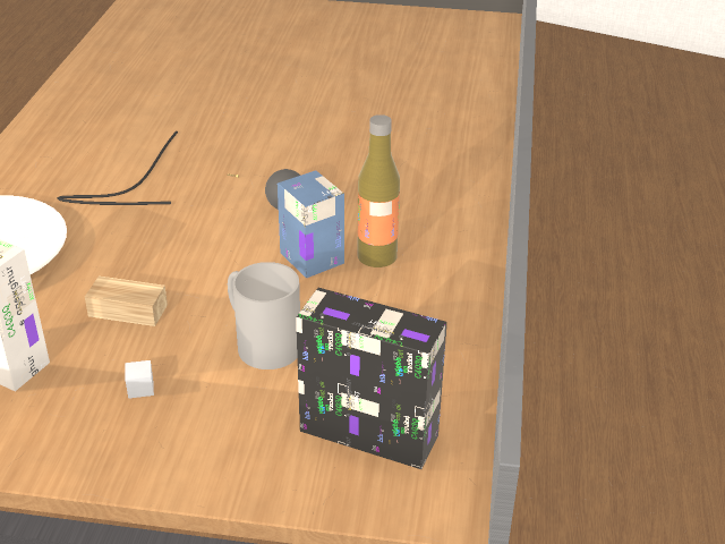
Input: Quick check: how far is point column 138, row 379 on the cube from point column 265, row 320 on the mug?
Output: The distance is about 0.6 feet.
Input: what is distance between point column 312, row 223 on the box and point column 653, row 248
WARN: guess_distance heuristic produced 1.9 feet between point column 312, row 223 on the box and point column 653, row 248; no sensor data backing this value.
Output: Around 6.2 feet.
